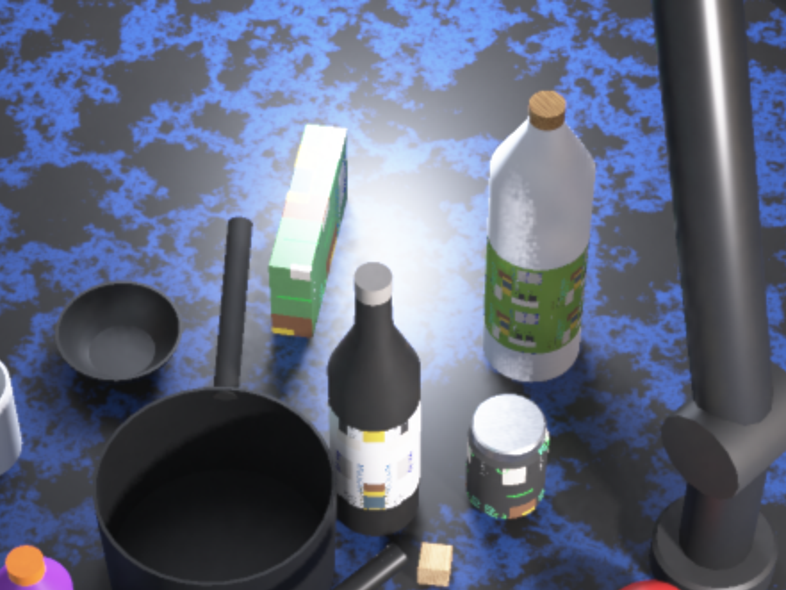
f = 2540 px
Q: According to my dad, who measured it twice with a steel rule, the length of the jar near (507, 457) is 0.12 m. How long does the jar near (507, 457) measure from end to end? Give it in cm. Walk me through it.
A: Physical size = 12.0 cm (your figure)
There's nothing to calculate: the length is 12.0 cm.
